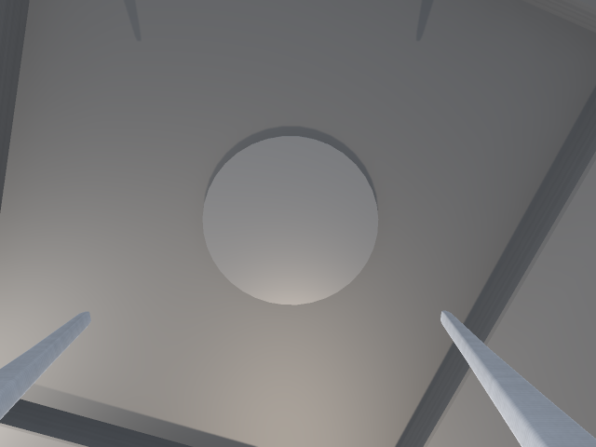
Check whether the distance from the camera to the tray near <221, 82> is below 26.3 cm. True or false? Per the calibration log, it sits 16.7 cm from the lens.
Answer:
True.
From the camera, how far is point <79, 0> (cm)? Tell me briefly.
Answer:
That's 15.8 cm.
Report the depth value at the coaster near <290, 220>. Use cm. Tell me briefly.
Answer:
The camera is 18.1 cm from the coaster near <290, 220>.
